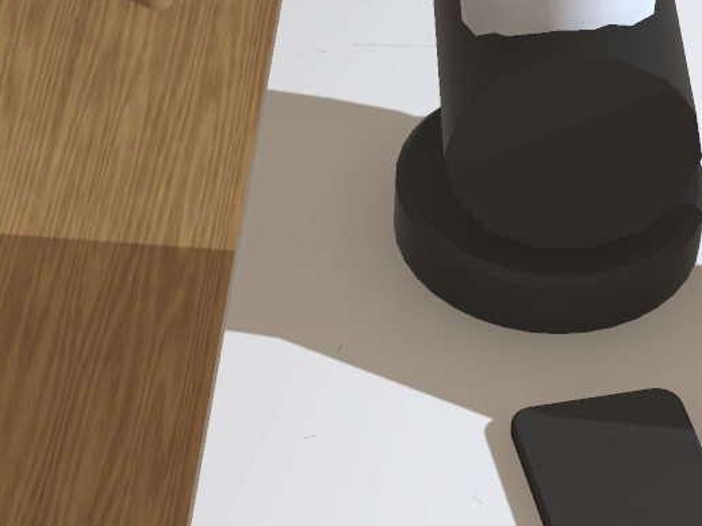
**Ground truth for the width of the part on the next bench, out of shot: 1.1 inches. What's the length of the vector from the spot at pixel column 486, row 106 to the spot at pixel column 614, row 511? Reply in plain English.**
Straight line: 6.7 inches.

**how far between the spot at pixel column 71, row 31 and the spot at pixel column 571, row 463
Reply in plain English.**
I get 51.2 inches.

